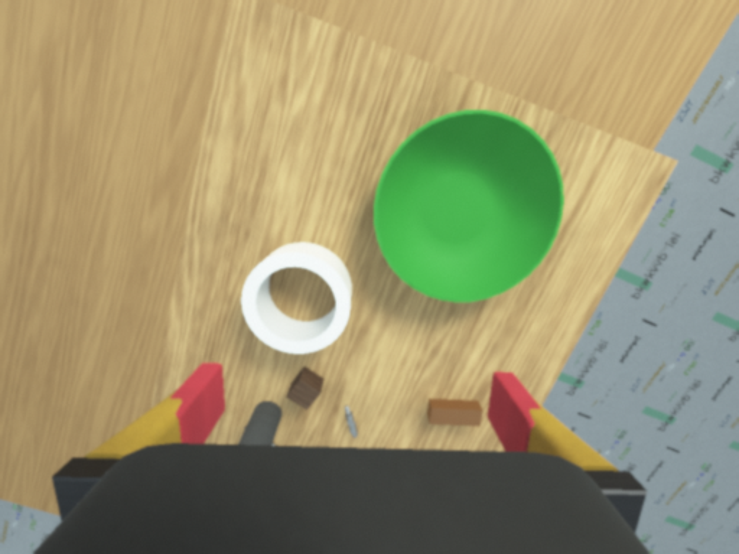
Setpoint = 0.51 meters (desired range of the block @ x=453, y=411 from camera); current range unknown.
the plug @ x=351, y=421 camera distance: 0.42 meters.
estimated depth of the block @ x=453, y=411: 0.41 meters.
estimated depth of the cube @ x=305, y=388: 0.38 meters.
